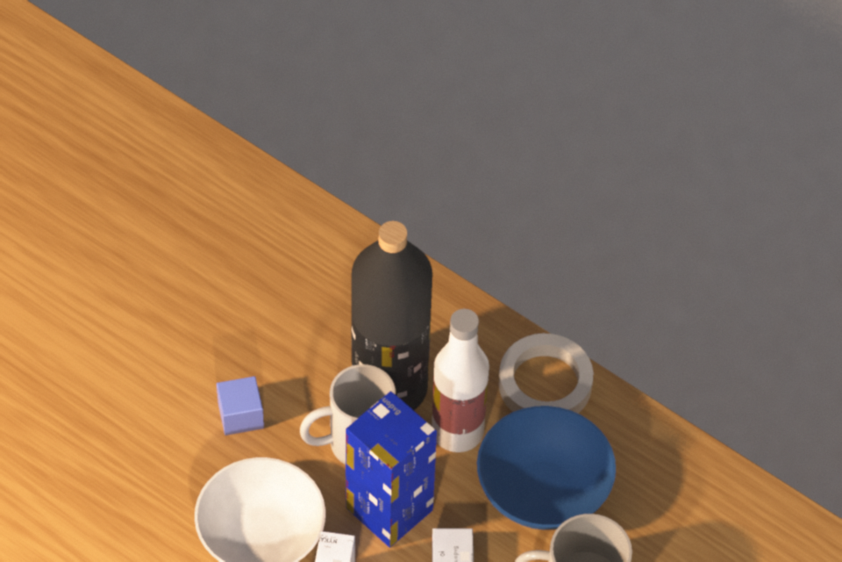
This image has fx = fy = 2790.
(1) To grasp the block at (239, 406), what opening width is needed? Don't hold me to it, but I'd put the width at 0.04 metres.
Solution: 0.05 metres
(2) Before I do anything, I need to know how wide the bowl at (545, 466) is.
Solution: 0.15 metres
